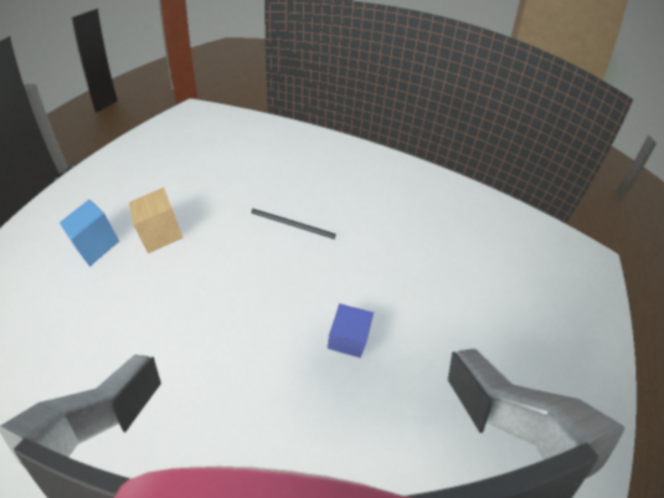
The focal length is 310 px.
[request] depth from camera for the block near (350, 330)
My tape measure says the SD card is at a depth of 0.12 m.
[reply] The camera is separated from the block near (350, 330) by 0.188 m.
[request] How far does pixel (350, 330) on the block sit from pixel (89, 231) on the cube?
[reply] The distance from pixel (89, 231) on the cube to pixel (350, 330) on the block is 0.236 m.
